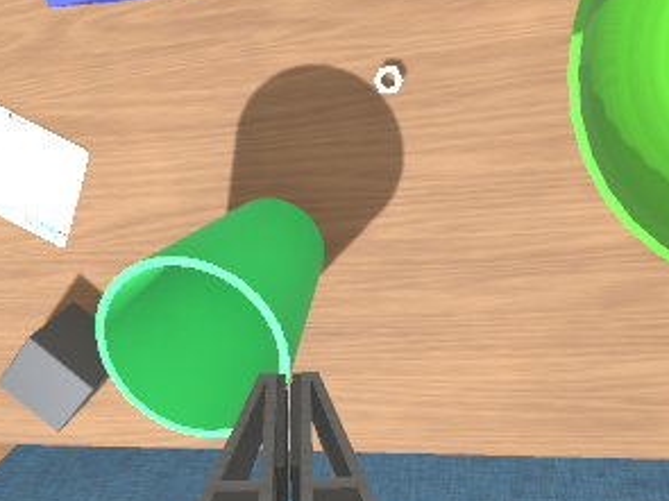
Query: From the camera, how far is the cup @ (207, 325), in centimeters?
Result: 27.9 cm.
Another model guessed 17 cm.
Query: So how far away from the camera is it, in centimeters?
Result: 27.9 cm.
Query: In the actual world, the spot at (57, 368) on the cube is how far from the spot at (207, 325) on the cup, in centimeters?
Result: 8.6 cm.
